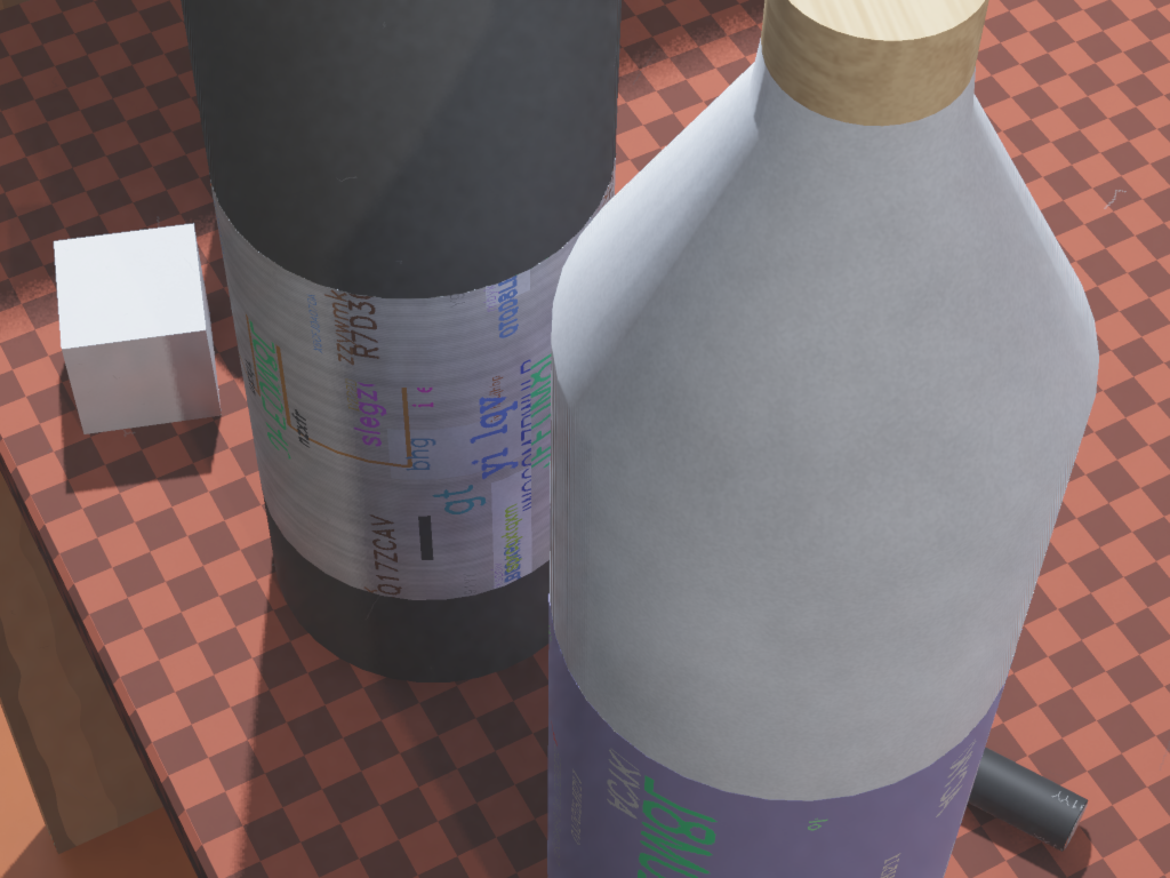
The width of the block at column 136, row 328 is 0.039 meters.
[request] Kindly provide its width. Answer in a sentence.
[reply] I'll go with the given 0.039 meters.
